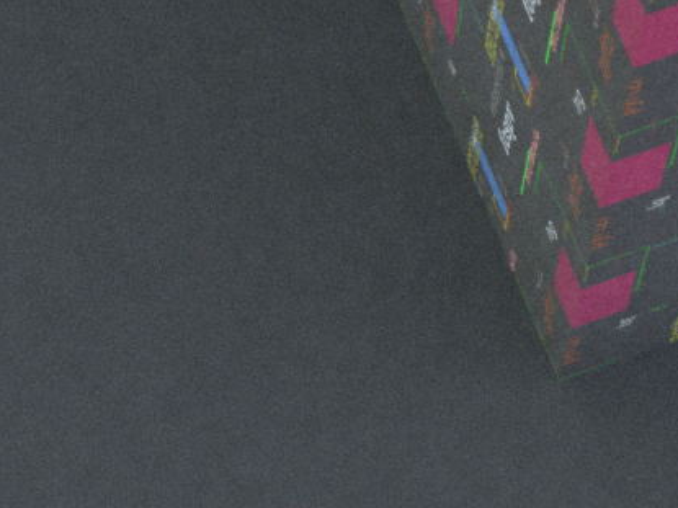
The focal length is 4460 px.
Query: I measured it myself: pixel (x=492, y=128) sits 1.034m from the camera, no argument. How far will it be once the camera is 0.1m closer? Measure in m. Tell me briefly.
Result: That comes to 0.934m.
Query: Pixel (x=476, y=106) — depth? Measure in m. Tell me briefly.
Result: The z-distance from the camera to pixel (x=476, y=106) is 1.044m.
